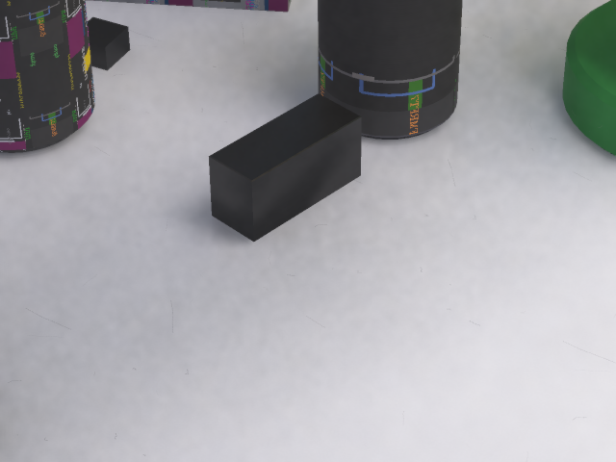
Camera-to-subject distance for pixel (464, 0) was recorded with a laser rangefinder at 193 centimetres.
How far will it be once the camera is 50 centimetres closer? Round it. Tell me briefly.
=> It works out to 143 centimetres.
